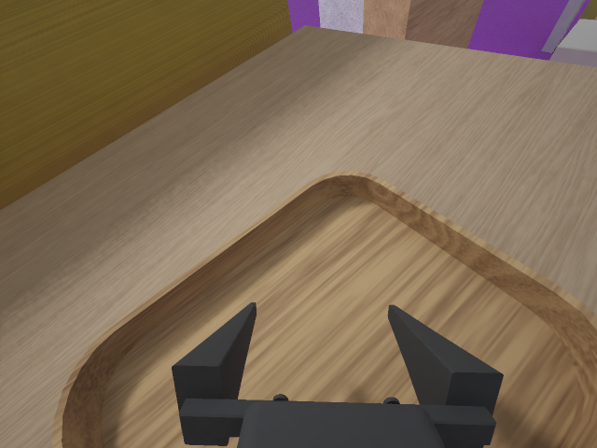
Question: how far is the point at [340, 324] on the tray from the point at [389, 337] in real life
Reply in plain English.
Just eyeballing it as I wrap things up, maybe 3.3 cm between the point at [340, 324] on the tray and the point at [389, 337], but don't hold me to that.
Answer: Straight-line distance, the point at [340, 324] on the tray to the point at [389, 337]: 3.4 cm.

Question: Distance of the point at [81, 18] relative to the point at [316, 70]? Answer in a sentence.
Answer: The distance from the point at [316, 70] to the point at [81, 18] is 34.6 cm.

